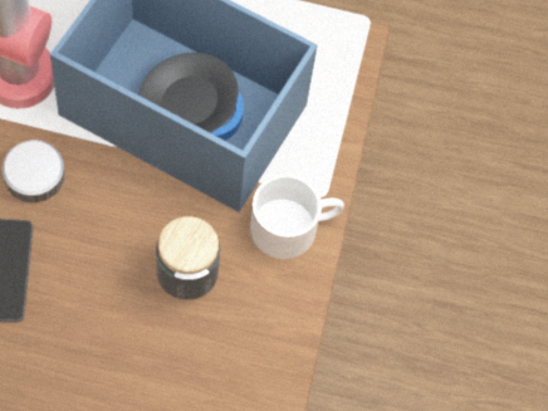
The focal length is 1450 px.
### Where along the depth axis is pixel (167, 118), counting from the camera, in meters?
1.9 m.

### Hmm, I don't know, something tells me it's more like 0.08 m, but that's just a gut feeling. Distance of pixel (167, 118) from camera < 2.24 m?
Yes.

